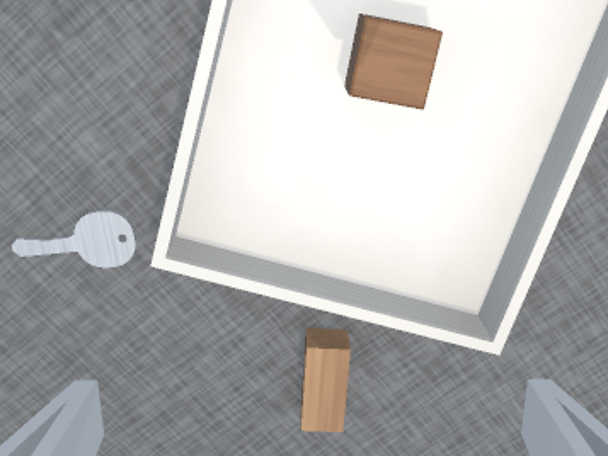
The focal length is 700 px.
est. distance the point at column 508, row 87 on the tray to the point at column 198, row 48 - 0.13 meters
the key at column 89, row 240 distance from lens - 0.32 meters
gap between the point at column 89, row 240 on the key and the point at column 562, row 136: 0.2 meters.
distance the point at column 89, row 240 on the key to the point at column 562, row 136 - 0.2 meters
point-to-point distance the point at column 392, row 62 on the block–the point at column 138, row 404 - 0.2 meters
